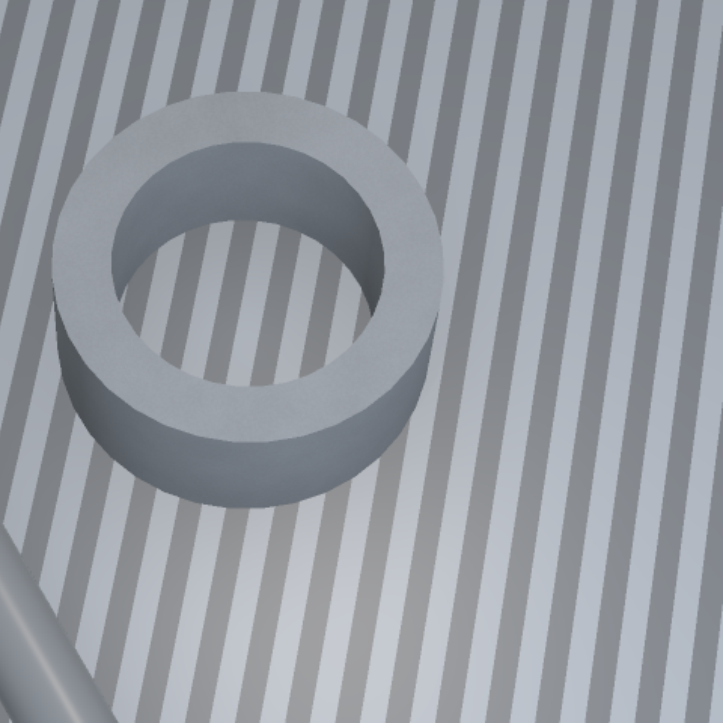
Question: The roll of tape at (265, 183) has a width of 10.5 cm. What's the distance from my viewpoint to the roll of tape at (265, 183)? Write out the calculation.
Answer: Real size: about 10.5 cm (your figure)
Edges: (54, 300), (439, 300)
Size in pixels = 439 - 54 = 385 px
Focal length: about 3030 px
Depth = focal length * real size / size in pixels = 3030 * 10.5 / 385 = 82.6 cm
